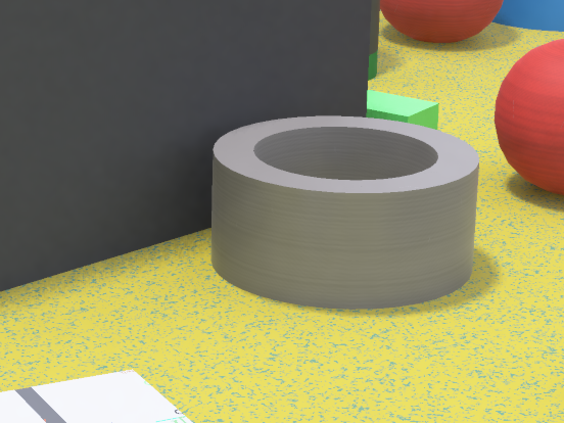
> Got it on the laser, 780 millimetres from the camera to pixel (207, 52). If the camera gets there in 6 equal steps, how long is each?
It works out to 130 millimetres.
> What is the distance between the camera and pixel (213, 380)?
658 millimetres from the camera.
